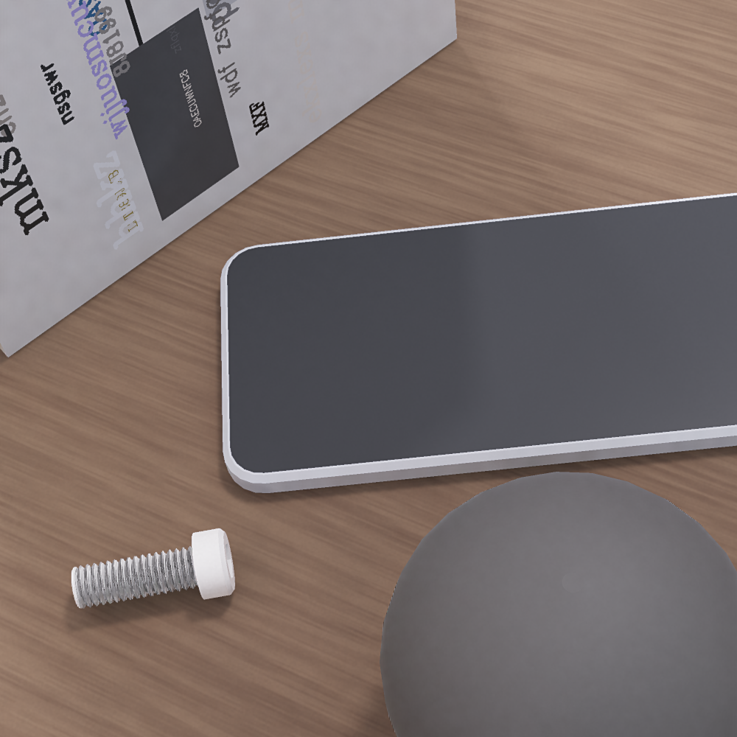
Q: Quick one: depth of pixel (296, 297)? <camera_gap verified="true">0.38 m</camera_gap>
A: It's 0.38 m away.
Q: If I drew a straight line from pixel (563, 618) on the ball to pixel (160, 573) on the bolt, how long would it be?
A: It comes to 0.11 m.
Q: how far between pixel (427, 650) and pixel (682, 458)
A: It comes to 0.11 m.
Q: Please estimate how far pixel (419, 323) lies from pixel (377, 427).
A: 0.03 m
